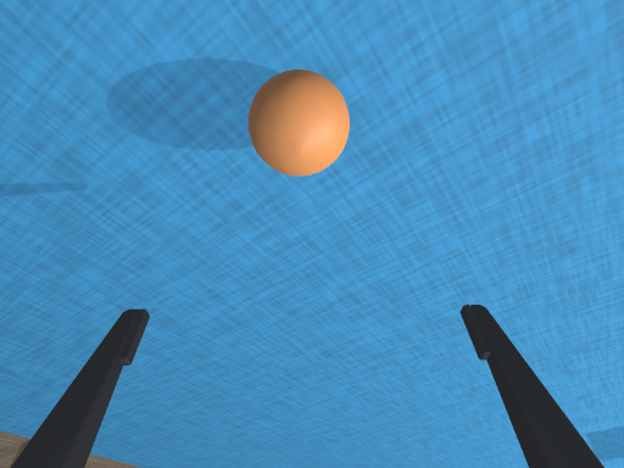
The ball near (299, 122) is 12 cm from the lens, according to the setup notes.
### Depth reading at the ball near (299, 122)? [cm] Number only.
12

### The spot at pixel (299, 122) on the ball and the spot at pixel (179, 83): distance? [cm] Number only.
6

